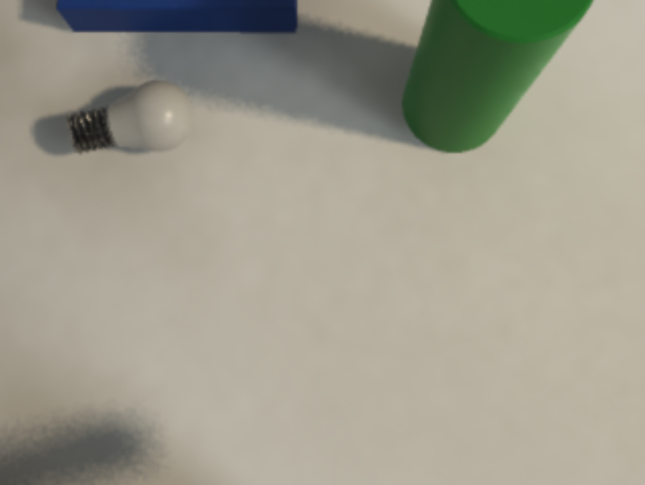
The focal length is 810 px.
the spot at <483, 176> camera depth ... 232 mm
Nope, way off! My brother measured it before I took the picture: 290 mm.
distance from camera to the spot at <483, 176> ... 290 mm
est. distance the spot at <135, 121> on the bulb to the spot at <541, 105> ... 143 mm
